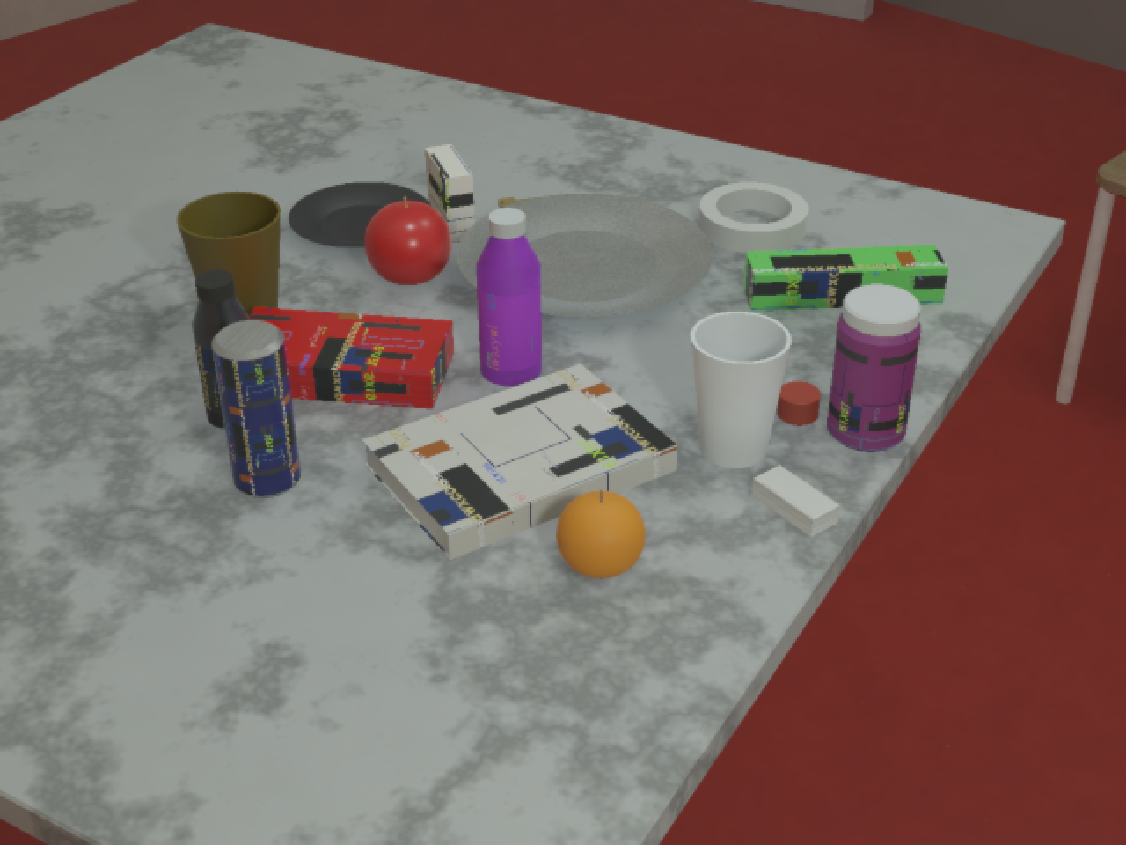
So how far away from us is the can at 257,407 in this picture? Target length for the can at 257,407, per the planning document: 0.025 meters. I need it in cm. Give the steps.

Real size ≈ 13.8 cm
Endpoints: (244, 320), (271, 494)
Size in pixels = √((271 − 244)² + (494 − 320)²) = 176 px
Focal length ≈ 1570 px
Depth = focal length × real size ÷ size in pixels = 1570 × 13.8 ÷ 176 = 123.1 cm
